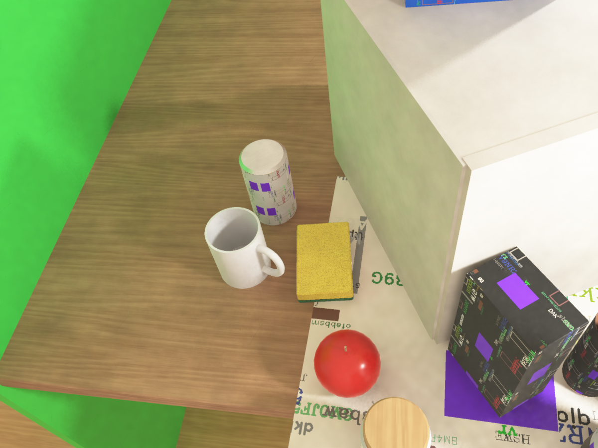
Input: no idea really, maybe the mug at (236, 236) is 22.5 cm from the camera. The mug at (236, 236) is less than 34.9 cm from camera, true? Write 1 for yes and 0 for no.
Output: 0
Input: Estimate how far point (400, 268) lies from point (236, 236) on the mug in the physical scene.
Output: 23.5 cm
